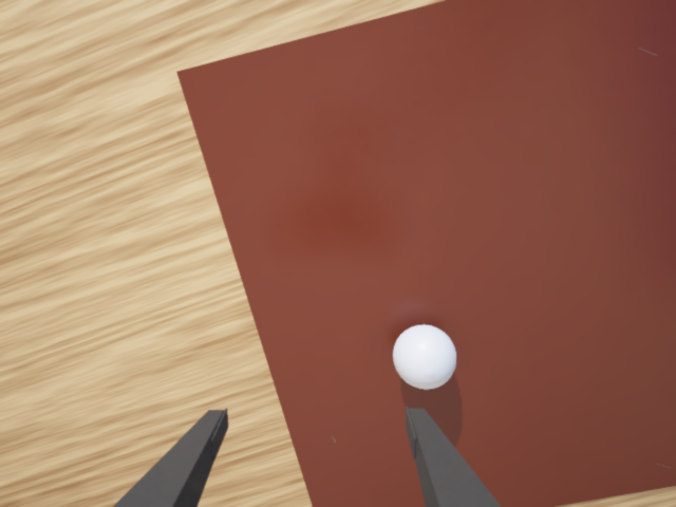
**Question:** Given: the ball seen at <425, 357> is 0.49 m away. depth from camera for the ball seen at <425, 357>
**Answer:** 0.49 m.

